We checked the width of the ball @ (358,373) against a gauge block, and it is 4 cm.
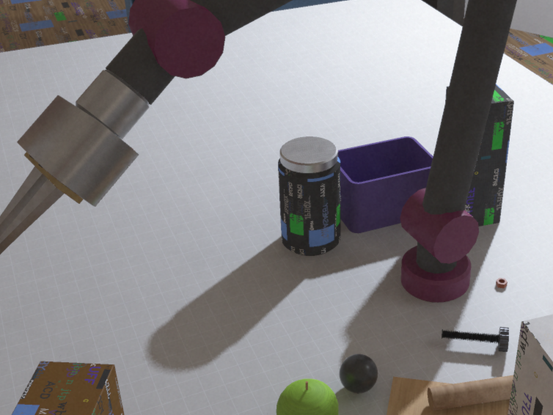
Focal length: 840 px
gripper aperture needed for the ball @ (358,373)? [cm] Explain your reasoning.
Real size = 4.0 cm (as stated)
So the width is 4.0 cm.
